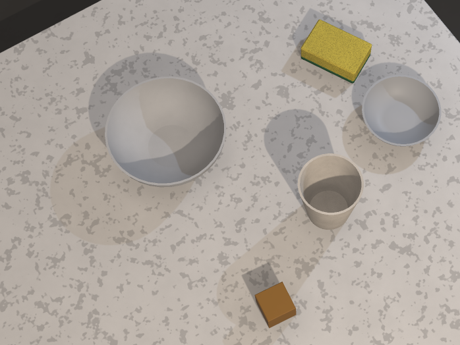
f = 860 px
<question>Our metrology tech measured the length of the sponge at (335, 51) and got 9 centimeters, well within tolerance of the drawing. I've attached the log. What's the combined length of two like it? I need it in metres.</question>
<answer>0.18m</answer>
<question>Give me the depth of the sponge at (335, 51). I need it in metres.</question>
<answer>1.212m</answer>
